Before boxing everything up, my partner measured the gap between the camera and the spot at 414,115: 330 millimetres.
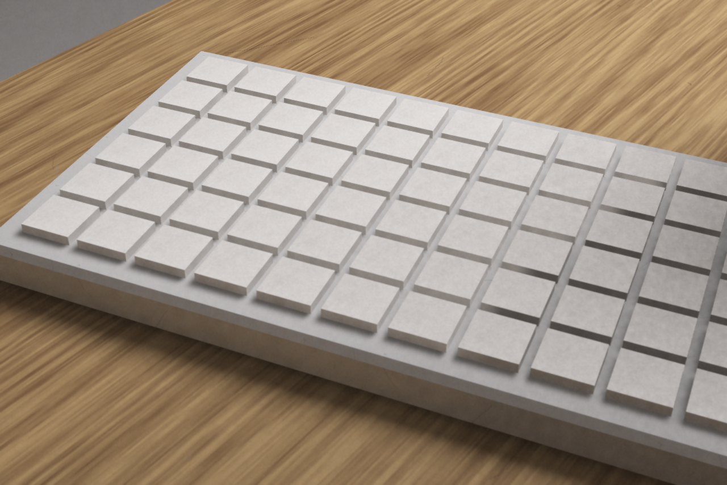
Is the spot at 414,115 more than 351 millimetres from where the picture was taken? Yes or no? no
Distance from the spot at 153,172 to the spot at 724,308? 153 millimetres
